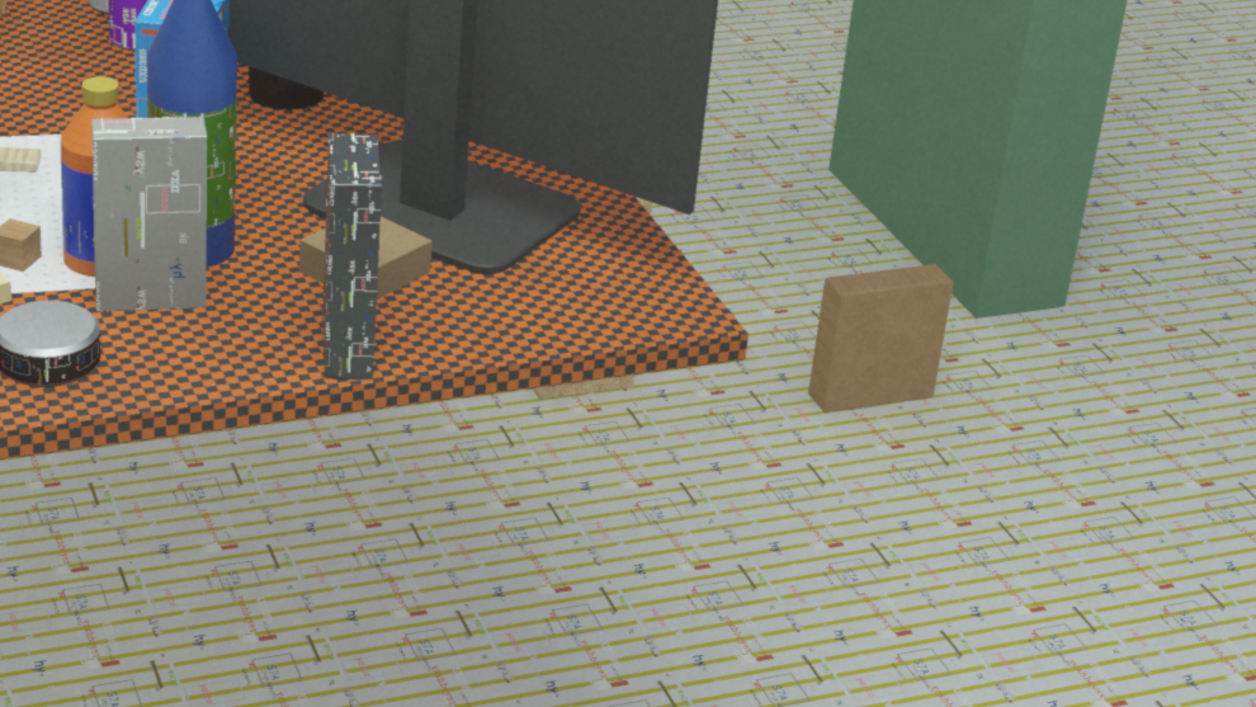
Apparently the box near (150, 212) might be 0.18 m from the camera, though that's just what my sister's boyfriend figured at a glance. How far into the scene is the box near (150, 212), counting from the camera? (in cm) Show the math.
Actual size ≈ 9.1 cm
Edges: (94, 215), (206, 212)
Size in pixels = √((206 - 94)² + (215 - 212)²) = 112 px
Focal length ≈ 2420 px
Depth = focal length × actual size / size in pixels = 2420 × 9.1 / 112 = 196.6 cm
